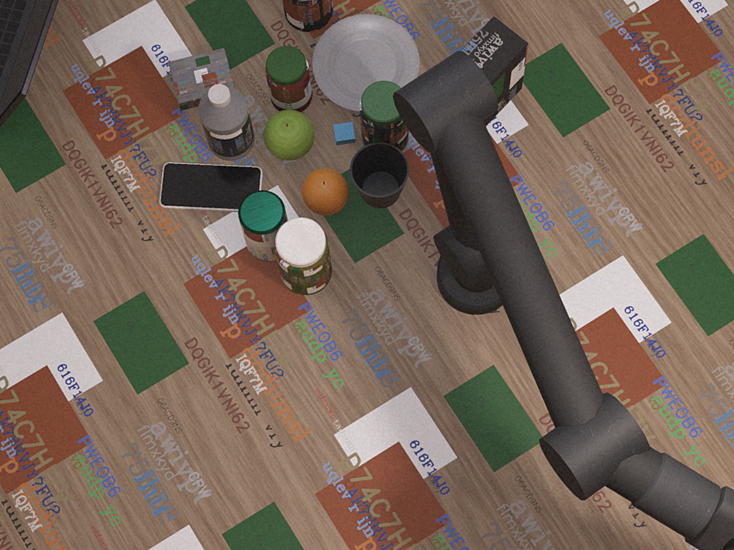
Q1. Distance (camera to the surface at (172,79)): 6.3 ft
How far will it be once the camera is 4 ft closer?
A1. 2.3 ft

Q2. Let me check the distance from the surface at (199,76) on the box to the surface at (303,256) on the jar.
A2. 1 ft

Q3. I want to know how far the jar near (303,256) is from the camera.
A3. 5.8 ft

